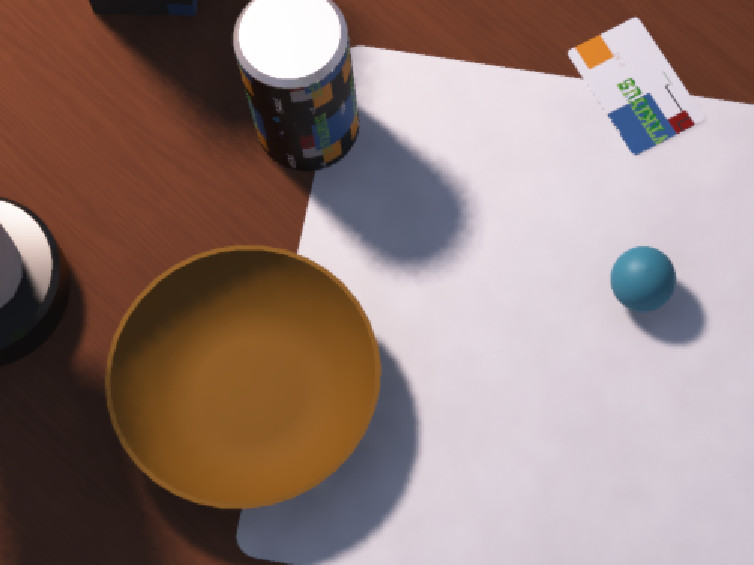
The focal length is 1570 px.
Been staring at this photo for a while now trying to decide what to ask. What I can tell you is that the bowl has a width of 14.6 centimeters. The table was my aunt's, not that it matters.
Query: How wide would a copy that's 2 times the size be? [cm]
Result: 29.2 centimeters
